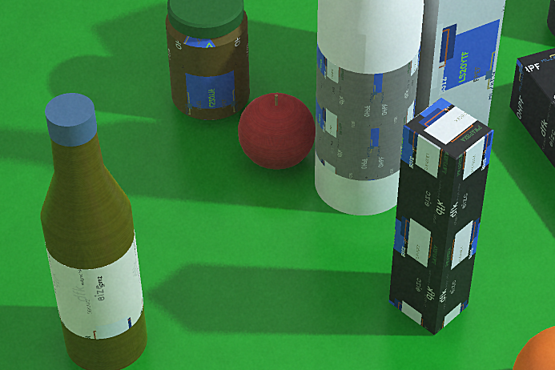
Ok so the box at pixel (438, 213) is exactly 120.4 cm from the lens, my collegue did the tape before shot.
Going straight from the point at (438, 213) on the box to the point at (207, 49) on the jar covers 35.2 cm.
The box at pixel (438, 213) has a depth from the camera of 120.4 cm.
